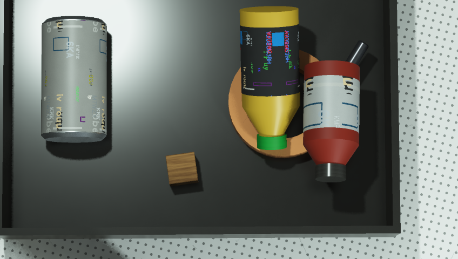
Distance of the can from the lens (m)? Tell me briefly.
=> About 1.77 meters.
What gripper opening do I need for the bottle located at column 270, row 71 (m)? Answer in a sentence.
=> I'd say 0.06 meters.
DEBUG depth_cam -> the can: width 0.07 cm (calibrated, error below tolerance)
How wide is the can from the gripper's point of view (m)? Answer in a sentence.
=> That 0.07 cm doesn't fit this picture. I'd estimate 0.07 meters.
